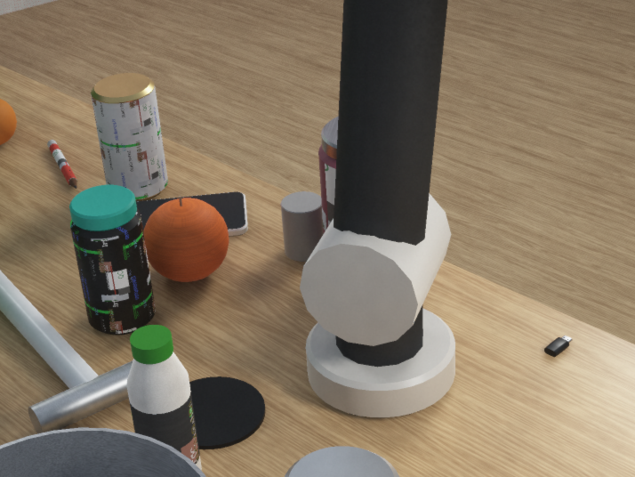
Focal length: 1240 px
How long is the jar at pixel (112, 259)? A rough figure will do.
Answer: I'd put the jar at pixel (112, 259) at 0.13 metres.
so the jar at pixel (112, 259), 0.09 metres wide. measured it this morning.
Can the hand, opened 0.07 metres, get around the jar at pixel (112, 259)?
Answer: no
